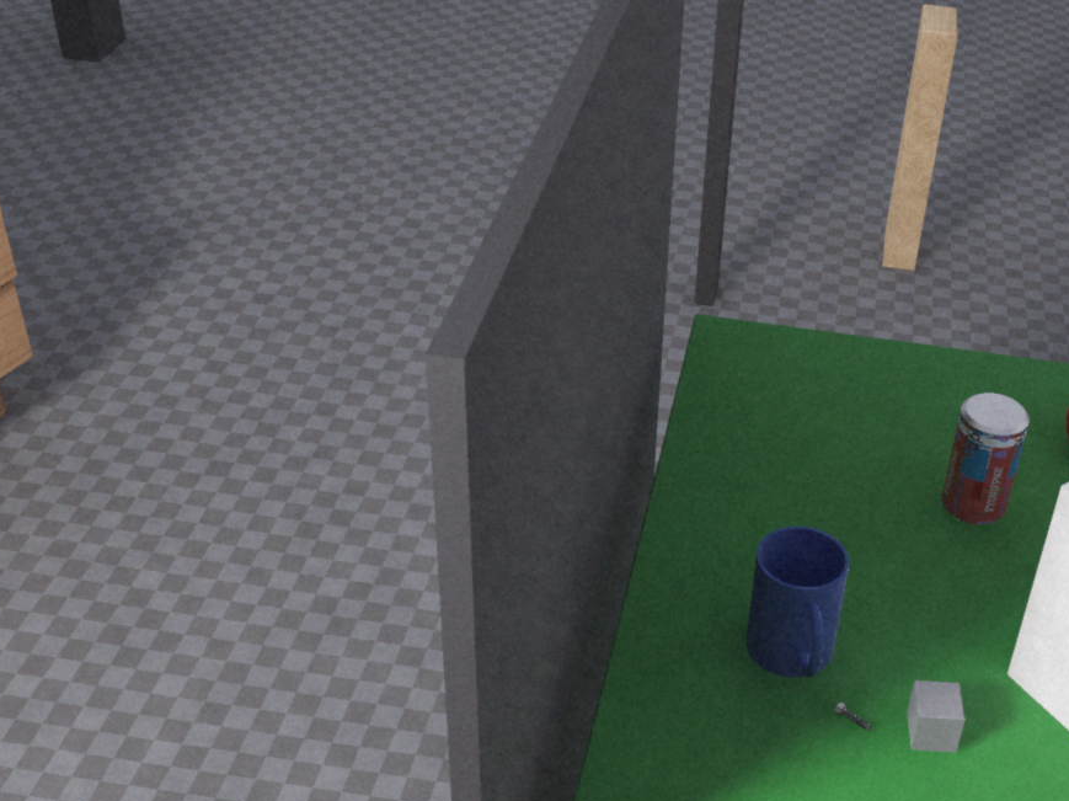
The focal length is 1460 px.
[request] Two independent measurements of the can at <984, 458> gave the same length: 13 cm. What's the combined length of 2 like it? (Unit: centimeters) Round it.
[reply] 26 cm.
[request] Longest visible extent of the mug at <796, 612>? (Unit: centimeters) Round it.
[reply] 13 cm.
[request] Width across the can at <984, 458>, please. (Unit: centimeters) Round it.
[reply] 6 cm.
